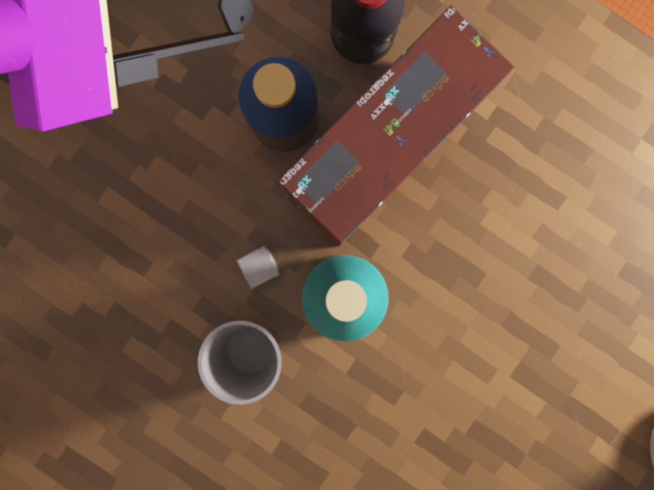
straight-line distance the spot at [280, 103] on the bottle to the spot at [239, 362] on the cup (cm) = 26.9
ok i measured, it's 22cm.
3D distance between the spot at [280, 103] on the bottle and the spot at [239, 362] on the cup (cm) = 22
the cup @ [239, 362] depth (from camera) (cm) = 71.1
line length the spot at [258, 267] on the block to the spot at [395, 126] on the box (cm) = 19.4
